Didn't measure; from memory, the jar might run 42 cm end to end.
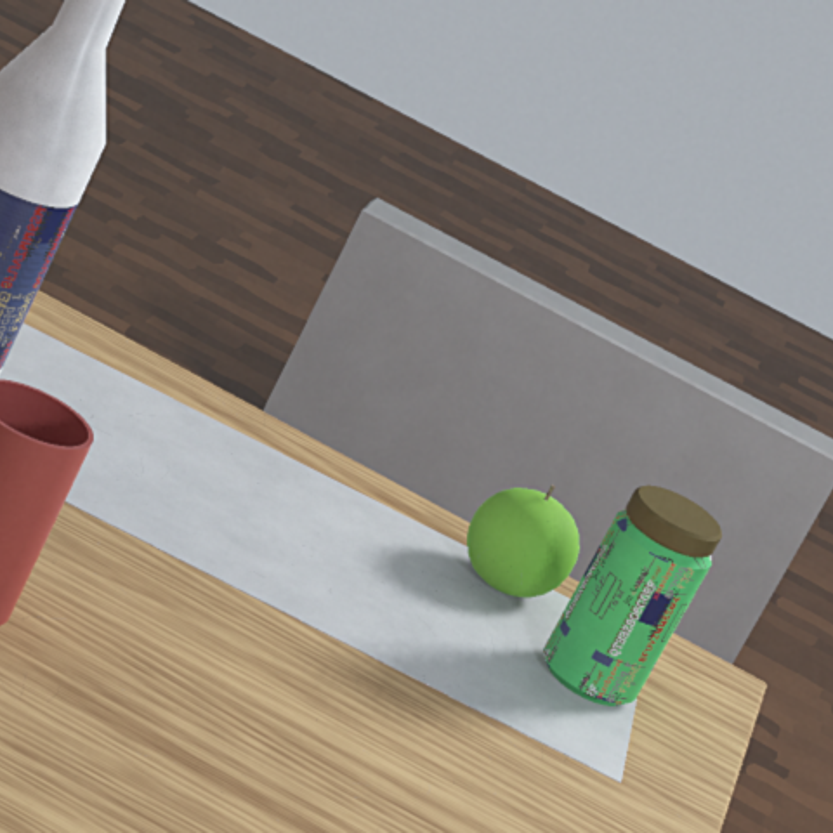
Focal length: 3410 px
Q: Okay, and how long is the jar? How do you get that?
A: Distance from the camera ~ 199.3 cm
Endpoints: (578, 695), (686, 498)
Apparent size = sqrt((686 - 578)**2 + (695 - 498)**2) = 225 px
True size = distance from the camera * apparent size / focal length = 199.3 * 225 / 3410 = 13.2 cm
